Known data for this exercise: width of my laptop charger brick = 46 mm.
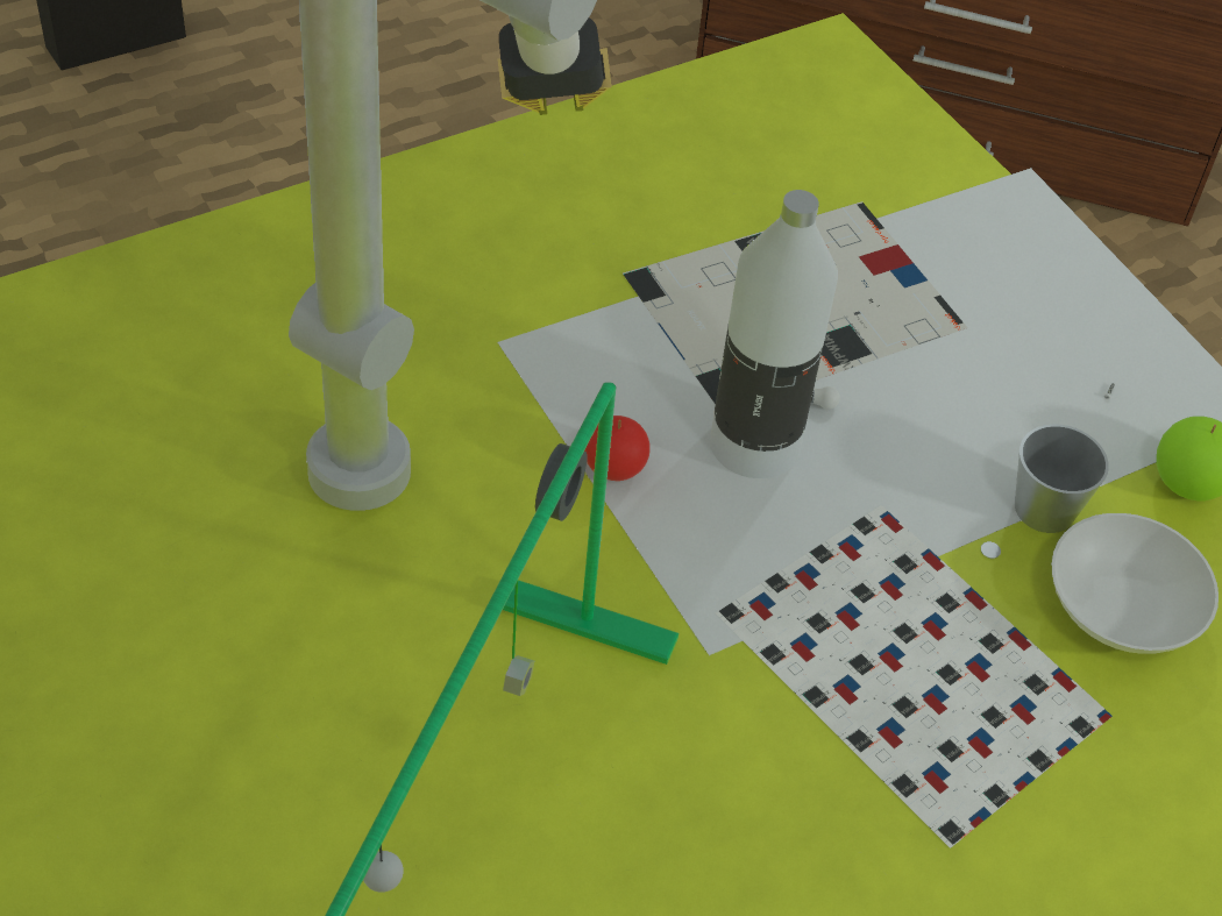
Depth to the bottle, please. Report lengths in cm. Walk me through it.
Real size ≈ 8.5 cm
Opposite edges: (728, 323), (823, 344)
Apparent size = √((823 − 728)² + (344 − 323)²) = 97 px
Focal length ≈ 1850 px
Distance = focal length × real size ÷ apparent size = 1850 × 8.5 ÷ 97 = 162.1 cm
